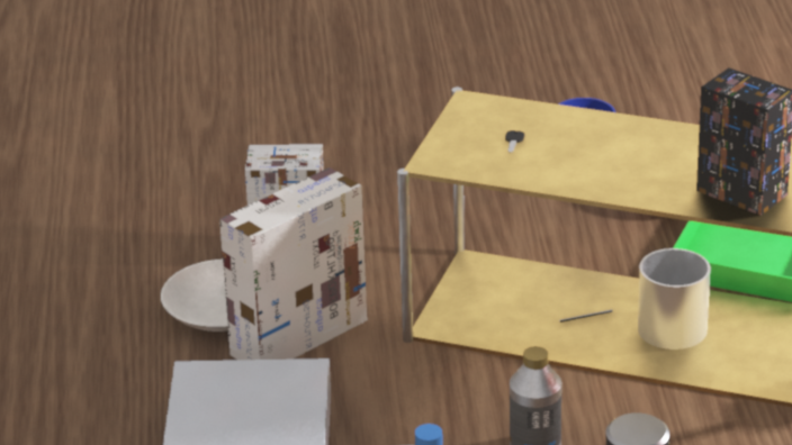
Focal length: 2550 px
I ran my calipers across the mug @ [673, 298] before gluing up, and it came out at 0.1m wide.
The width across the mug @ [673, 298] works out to 0.1m.
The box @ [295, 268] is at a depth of 3.7m.
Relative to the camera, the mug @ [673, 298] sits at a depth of 3.71m.
